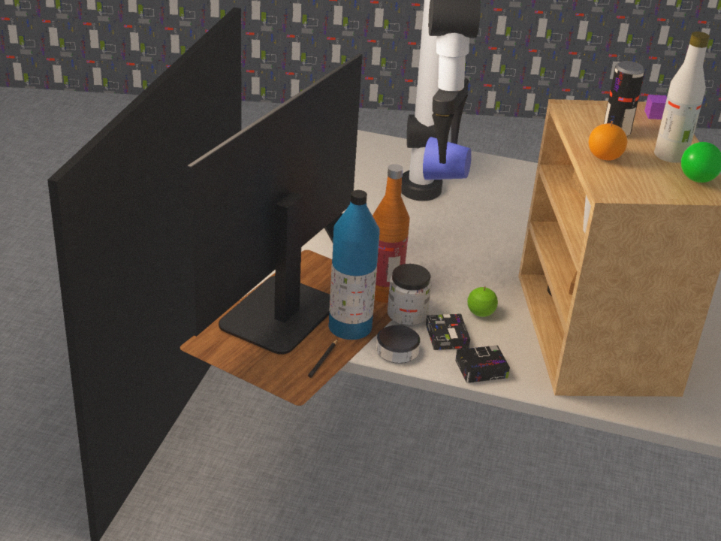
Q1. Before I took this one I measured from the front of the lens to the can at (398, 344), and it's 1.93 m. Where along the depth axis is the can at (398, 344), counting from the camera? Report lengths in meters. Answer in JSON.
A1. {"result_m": 1.93}

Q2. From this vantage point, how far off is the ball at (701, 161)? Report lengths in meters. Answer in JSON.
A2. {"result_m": 1.7}

